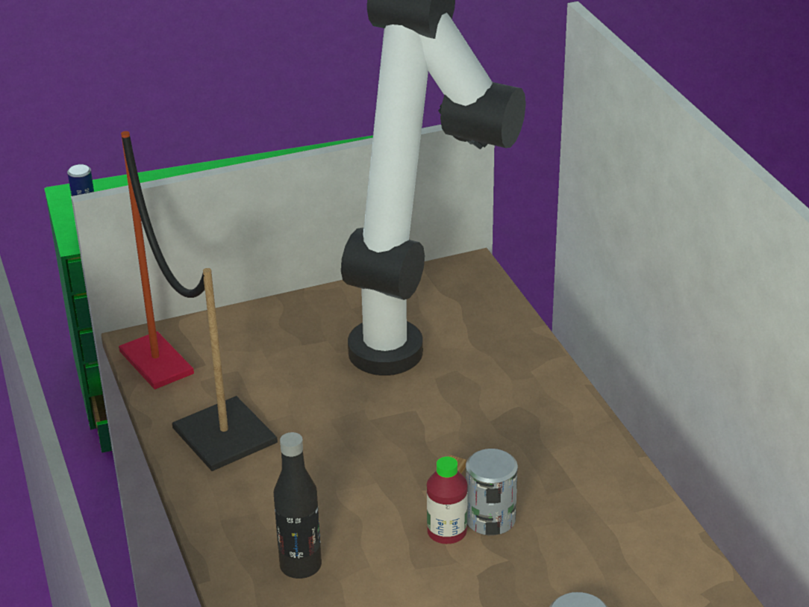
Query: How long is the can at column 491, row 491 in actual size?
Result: About 0.13 meters.
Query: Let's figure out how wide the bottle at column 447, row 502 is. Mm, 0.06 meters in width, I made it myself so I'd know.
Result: 0.06 meters.
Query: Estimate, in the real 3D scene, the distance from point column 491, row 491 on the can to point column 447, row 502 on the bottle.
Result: About 0.07 meters.
